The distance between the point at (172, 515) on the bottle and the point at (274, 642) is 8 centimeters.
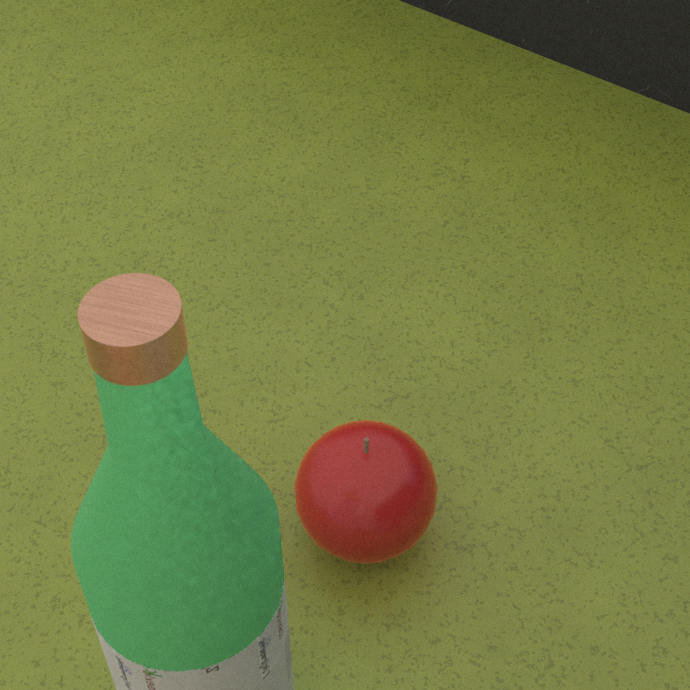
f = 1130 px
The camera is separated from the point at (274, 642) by 36 centimeters.
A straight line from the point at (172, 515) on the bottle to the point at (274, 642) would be 8 centimeters long.
